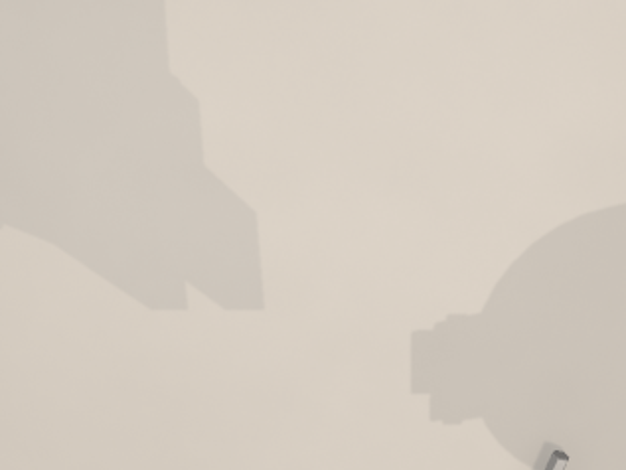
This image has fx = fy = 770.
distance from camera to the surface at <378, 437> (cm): 20.1
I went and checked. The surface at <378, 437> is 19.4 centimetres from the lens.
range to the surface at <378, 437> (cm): 19.4
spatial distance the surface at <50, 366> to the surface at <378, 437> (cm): 8.9
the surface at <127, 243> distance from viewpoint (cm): 18.4
